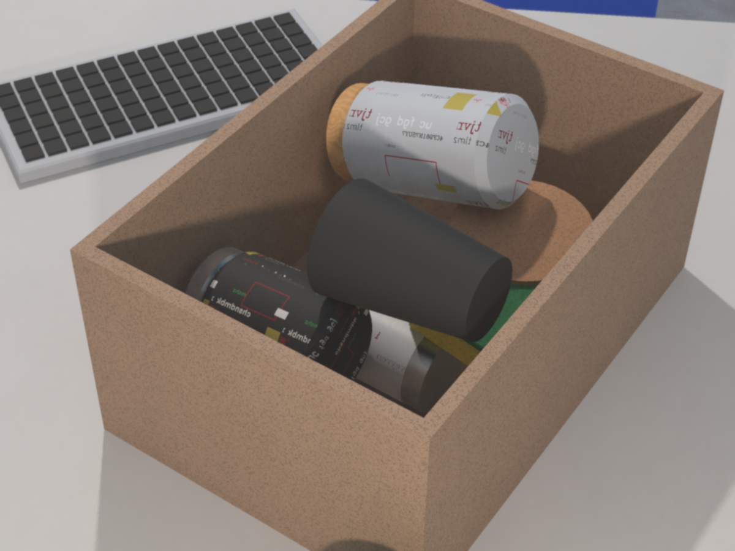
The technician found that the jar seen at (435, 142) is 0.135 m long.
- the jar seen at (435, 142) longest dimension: 0.135 m
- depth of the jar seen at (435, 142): 0.844 m
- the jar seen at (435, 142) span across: 0.069 m
